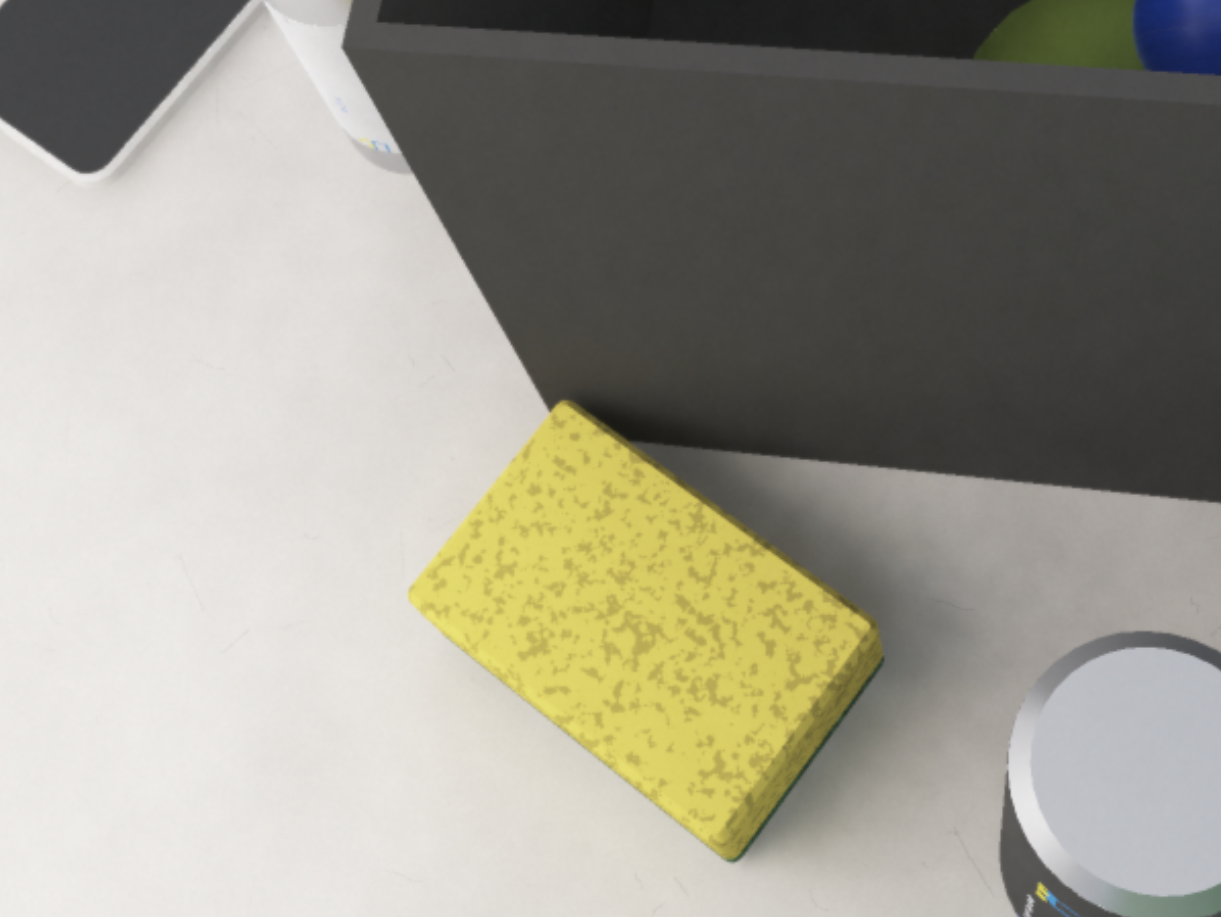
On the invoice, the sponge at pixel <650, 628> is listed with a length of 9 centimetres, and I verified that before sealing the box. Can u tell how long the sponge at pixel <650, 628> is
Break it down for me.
Physical span = 9.0 cm, as given
So the length is 9.0 cm.
